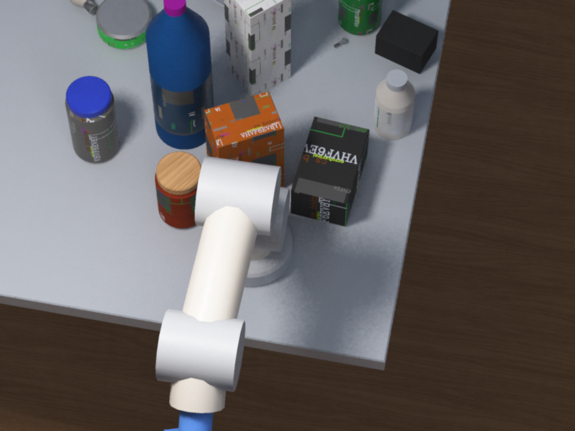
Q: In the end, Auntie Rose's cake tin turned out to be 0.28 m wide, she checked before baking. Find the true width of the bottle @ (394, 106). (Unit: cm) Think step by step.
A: Distance ≈ 265.7 cm
Endpoints: (375, 103), (413, 106)
Apparent span = √((413 - 375)² + (106 - 103)²) = 38 px
Focal length ≈ 1840 px
Real span = distance · apparent span / focal length = 265.7 · 38 / 1840 = 5.5 cm
